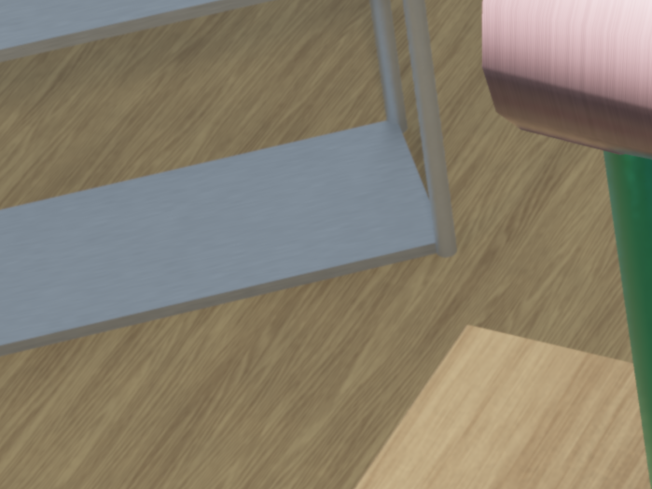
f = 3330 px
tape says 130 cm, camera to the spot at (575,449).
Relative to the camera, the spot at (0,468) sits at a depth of 216 cm.
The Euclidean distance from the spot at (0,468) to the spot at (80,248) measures 21 cm.
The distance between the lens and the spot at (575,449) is 130 cm.
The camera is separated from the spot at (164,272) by 228 cm.
